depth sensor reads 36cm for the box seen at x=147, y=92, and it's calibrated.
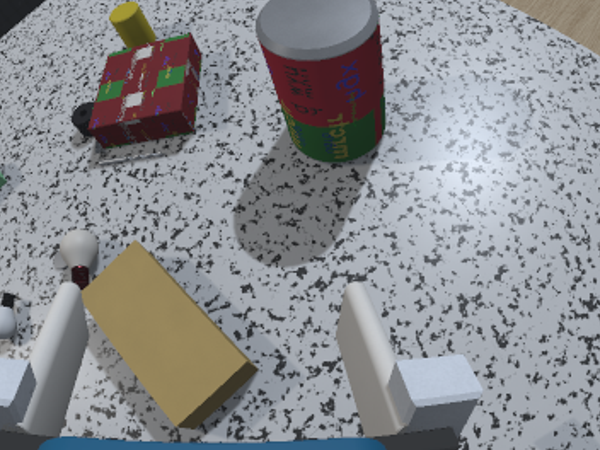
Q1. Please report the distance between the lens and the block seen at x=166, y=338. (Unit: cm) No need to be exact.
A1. 26

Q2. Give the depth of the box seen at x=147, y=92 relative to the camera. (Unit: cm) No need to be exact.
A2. 36

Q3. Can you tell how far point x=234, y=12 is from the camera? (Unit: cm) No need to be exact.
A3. 44

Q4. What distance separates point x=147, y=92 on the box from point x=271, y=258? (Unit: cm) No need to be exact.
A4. 17

